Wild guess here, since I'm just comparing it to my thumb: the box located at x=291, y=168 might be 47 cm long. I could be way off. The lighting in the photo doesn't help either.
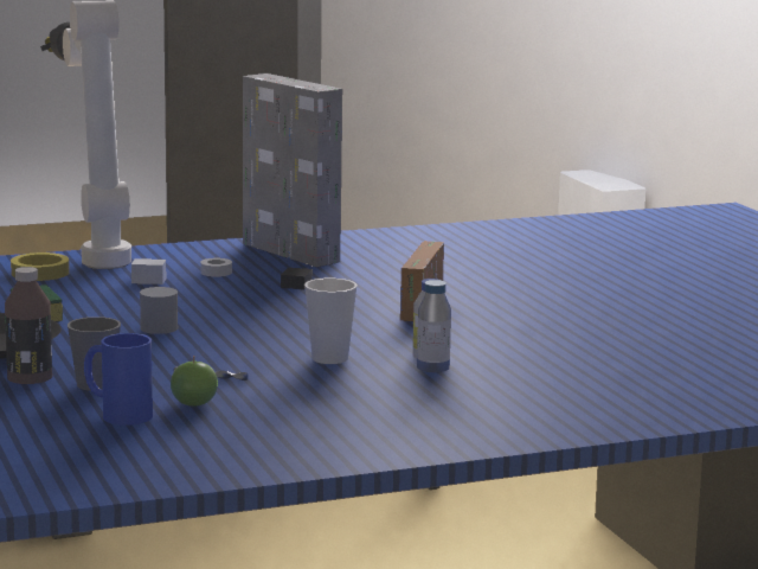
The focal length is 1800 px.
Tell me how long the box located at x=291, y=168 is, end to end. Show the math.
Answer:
Depth ≈ 320.1 cm
Edges: (292, 78), (292, 259)
Apparent size = 259 - 78 = 181 px
Actual size = depth · apparent size / focal length = 320.1 · 181 / 1800 = 32.2 cm
